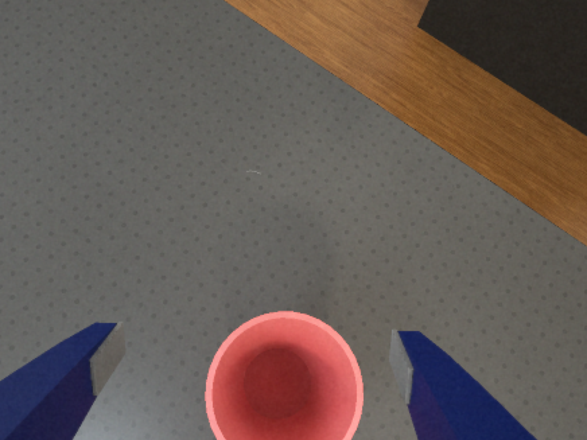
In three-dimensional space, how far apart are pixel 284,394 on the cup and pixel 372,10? about 1513 millimetres
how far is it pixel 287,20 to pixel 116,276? about 1381 millimetres
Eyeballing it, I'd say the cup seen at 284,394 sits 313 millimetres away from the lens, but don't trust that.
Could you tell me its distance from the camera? about 310 millimetres
